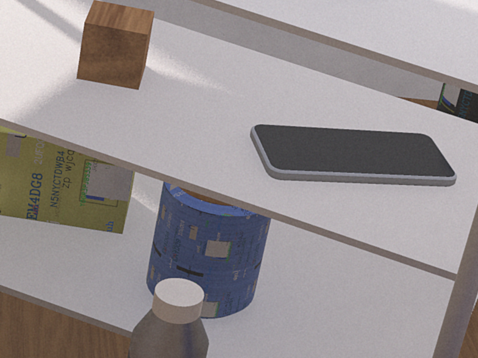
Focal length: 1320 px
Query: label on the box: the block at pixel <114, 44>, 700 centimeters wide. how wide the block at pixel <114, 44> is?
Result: 700 centimeters can't be right. It looks like about 4.8 centimeters.
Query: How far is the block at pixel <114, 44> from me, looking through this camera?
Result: 97.2 centimeters.
